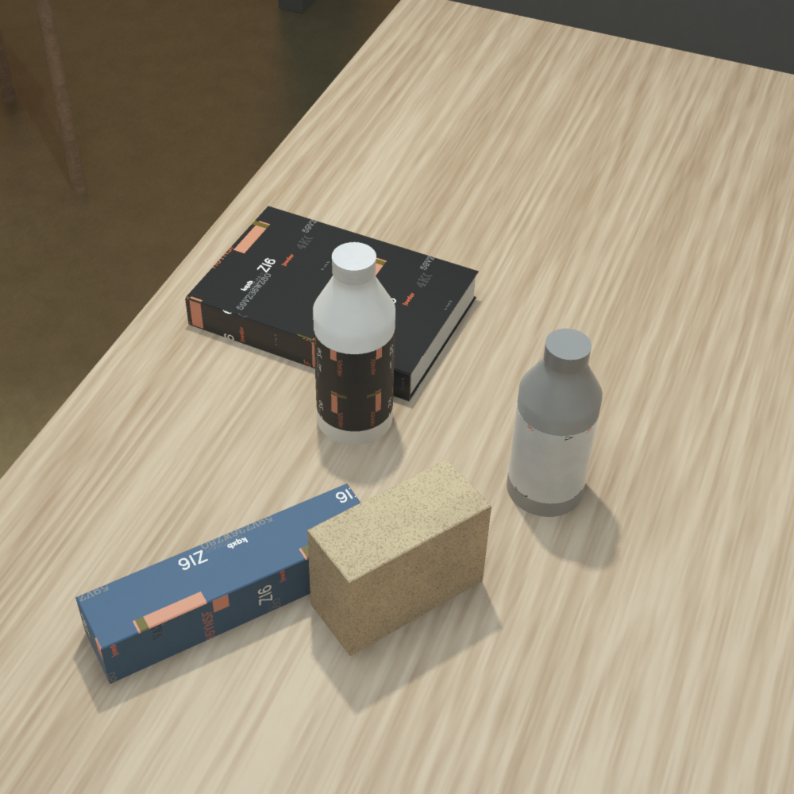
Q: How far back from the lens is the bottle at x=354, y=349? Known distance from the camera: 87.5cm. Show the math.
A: Depth = 87.5 cm, as given
Answer: 87.5 cm
